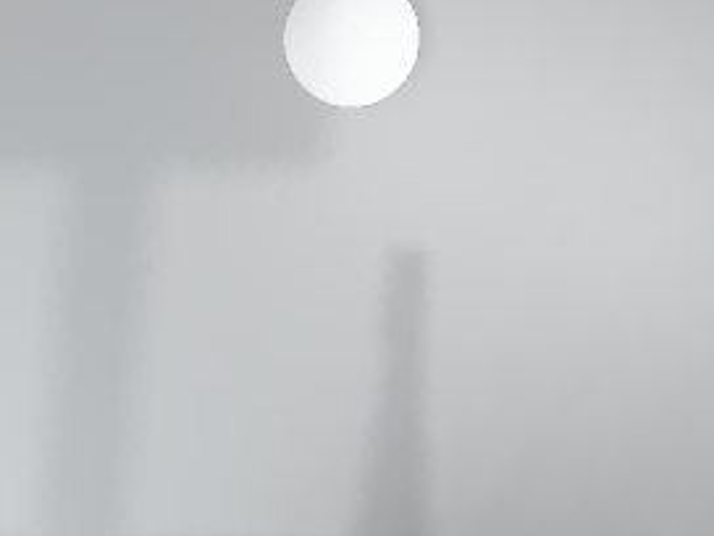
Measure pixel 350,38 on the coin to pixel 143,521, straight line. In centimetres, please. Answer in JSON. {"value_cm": 10.2}
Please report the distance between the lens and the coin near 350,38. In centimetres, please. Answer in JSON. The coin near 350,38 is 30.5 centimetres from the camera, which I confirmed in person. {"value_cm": 30.5}
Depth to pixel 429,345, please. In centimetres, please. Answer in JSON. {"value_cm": 31}
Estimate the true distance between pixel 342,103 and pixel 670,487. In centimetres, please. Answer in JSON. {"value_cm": 9}
